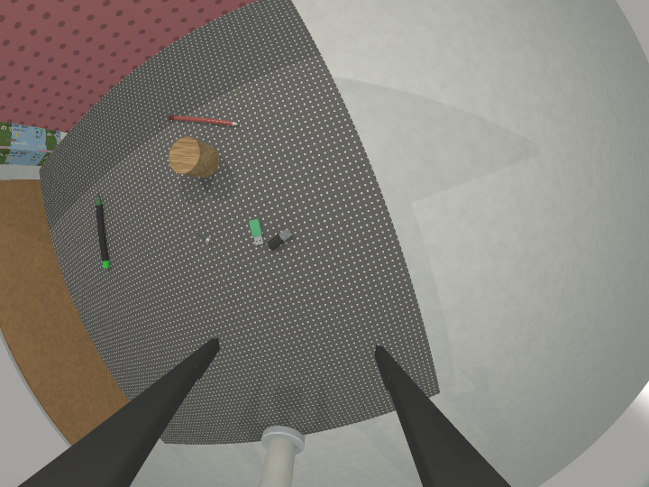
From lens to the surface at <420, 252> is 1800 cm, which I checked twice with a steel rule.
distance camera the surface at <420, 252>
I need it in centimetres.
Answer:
1800 cm can't be right. It looks like about 100.1 cm.
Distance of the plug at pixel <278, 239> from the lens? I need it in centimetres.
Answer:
35 cm
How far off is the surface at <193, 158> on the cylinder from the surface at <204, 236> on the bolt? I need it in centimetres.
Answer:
12.3 cm
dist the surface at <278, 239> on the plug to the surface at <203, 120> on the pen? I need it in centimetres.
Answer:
21.7 cm
